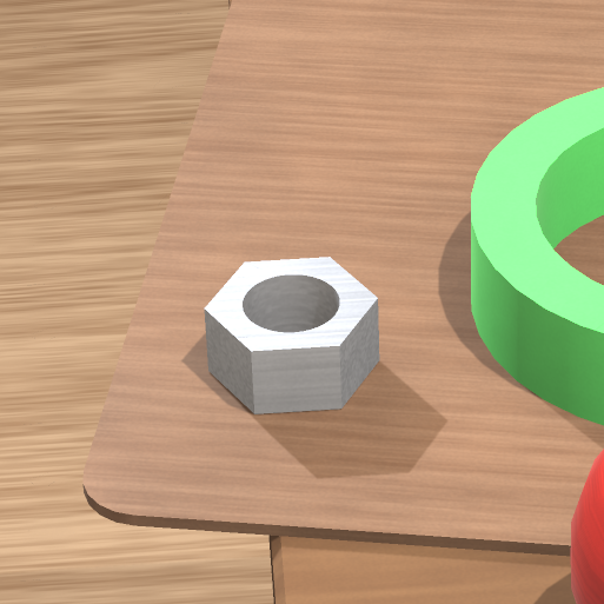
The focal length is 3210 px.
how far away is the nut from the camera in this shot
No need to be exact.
67 cm
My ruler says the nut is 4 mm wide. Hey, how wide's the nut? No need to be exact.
It looks closer to 4 cm, so I'd double-check that 4 mm.
